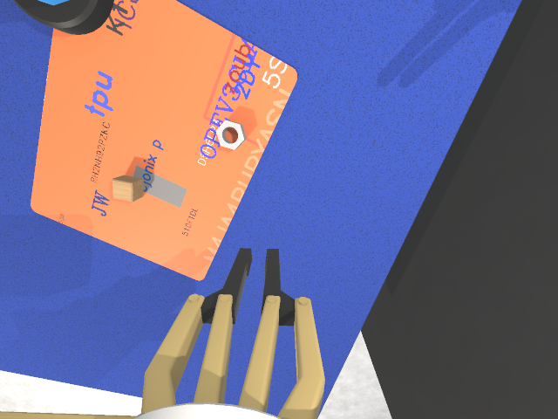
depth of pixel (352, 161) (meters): 0.26
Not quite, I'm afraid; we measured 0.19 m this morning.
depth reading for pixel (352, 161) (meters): 0.19
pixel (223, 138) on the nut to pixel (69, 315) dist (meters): 0.26
